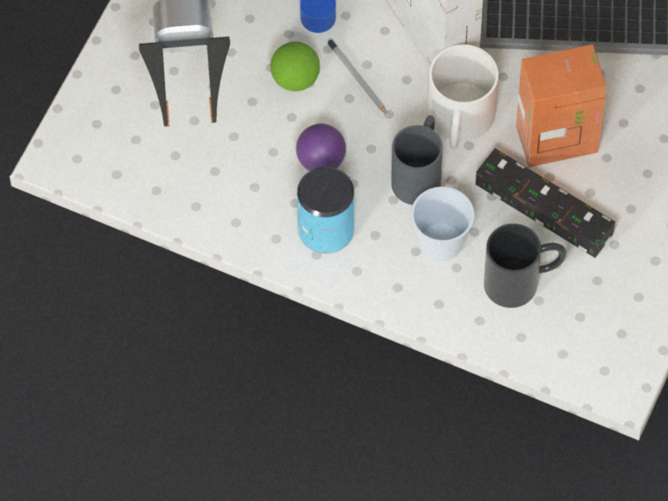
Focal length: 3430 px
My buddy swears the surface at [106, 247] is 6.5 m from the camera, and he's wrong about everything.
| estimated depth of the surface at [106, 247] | 5.6 m |
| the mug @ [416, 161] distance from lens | 4.6 m |
